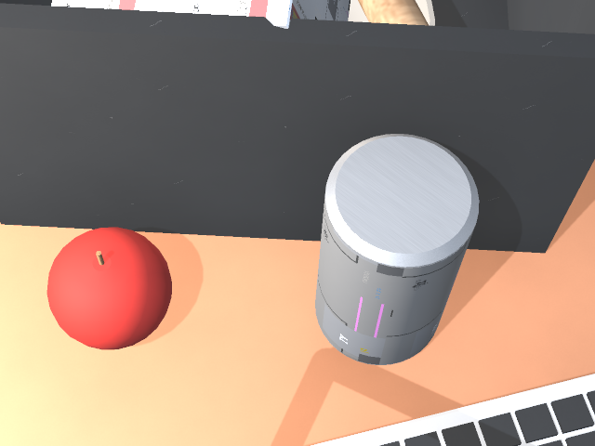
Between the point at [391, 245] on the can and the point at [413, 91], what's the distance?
Somewhere around 0.068 metres.
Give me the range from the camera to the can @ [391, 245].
Estimated at 0.413 metres.
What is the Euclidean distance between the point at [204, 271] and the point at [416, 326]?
approx 0.127 metres
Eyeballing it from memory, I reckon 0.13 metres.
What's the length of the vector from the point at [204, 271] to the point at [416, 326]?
Around 0.127 metres.
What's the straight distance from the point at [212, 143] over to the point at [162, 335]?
Close to 0.114 metres.
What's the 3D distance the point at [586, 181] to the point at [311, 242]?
Approximately 0.163 metres.
